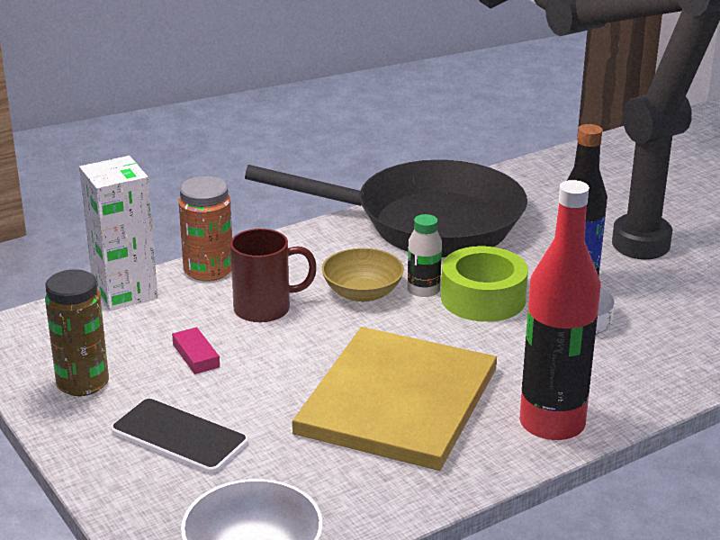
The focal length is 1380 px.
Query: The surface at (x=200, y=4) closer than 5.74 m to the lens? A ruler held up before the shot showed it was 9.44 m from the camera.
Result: No.
